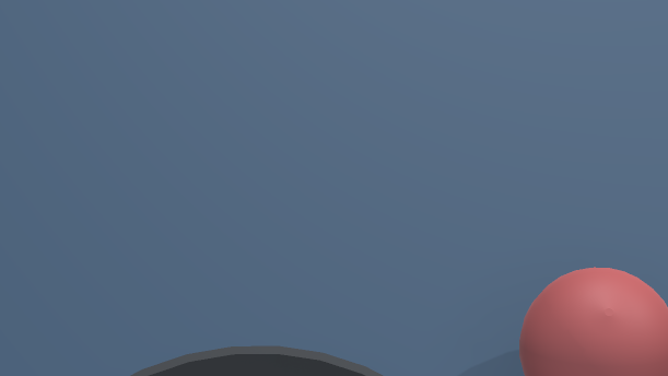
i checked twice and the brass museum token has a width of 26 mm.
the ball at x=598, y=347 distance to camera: 541 mm.
